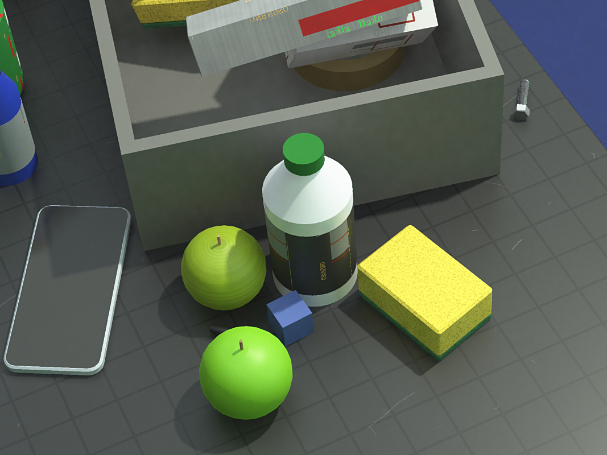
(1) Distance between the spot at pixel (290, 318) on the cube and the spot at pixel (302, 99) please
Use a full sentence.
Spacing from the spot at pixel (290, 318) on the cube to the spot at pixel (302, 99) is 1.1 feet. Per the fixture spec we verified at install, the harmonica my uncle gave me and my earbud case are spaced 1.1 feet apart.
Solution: In the real scene, the spot at pixel (290, 318) on the cube and the spot at pixel (302, 99) are separated by 1.1 feet, point to point.
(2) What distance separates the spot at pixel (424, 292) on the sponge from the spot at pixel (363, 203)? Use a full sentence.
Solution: Going straight from the spot at pixel (424, 292) on the sponge to the spot at pixel (363, 203) covers 0.6 feet.
